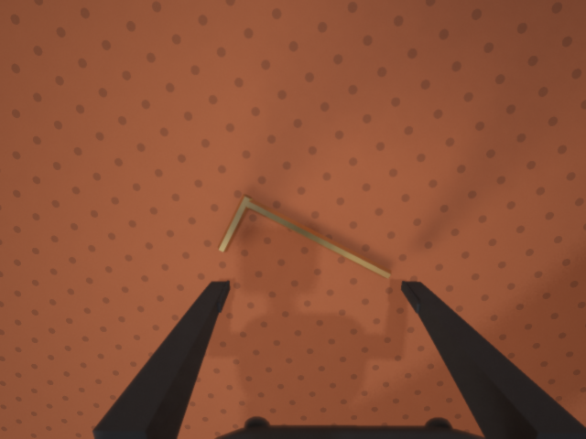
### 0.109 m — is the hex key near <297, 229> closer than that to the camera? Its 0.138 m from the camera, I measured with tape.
No

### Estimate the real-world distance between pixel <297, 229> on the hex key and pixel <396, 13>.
0.097 m

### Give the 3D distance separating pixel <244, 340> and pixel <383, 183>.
0.111 m

